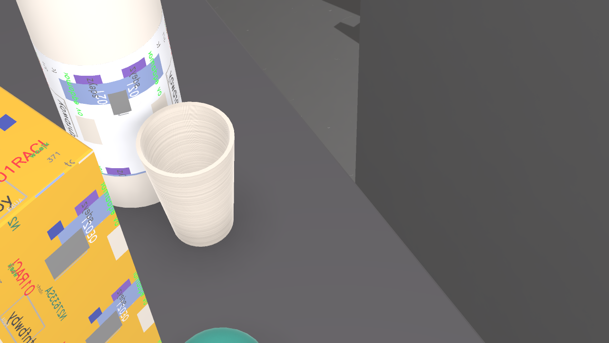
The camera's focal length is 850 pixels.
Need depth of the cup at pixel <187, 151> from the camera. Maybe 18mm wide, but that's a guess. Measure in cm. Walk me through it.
Physical size ~ 6.0 cm
Edges: (155, 191), (233, 154)
Size in the image = sqrt((233 - 155)**2 + (191 - 154)**2) = 86 px
Distance = focal length * physical size / size in the image = 850 * 6.0 / 86 = 59.3 cm
